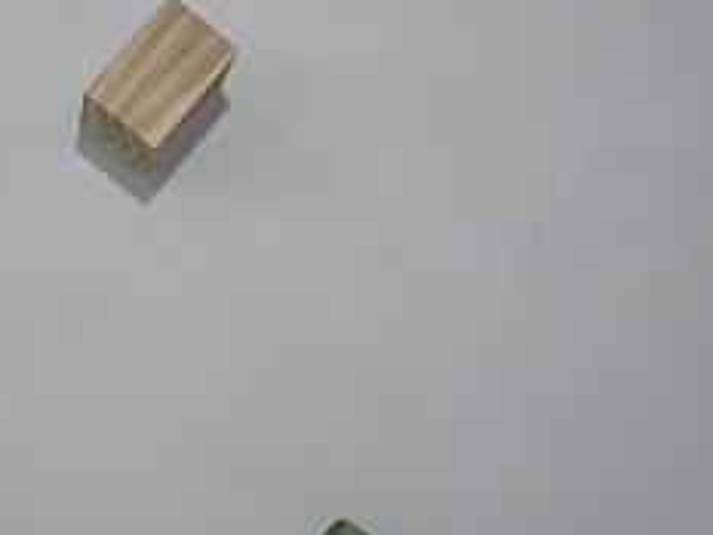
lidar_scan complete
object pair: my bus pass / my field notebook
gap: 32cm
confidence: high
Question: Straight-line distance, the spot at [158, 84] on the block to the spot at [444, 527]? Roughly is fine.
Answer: 25cm

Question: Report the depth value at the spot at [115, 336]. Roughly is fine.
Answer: 47cm

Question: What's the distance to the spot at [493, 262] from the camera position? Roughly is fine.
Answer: 53cm

